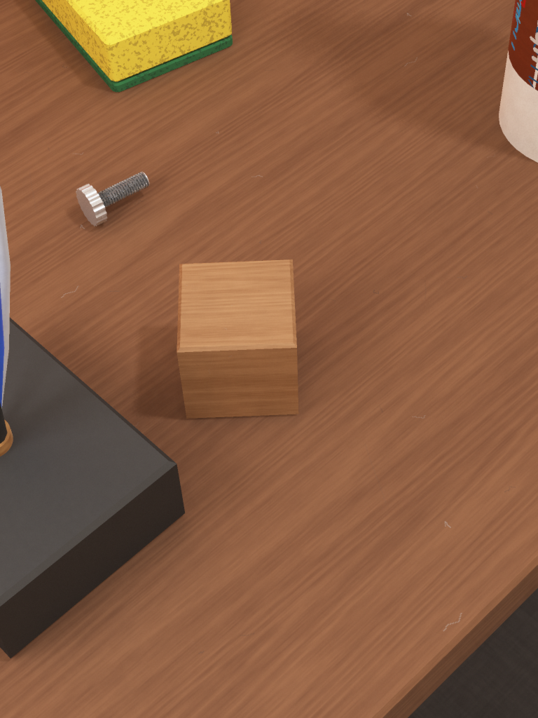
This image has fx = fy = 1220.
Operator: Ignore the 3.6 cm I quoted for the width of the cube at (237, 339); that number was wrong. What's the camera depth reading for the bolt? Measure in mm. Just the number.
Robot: 565
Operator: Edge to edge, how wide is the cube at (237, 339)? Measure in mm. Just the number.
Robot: 45
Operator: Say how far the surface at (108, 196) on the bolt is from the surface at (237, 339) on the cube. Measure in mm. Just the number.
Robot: 136
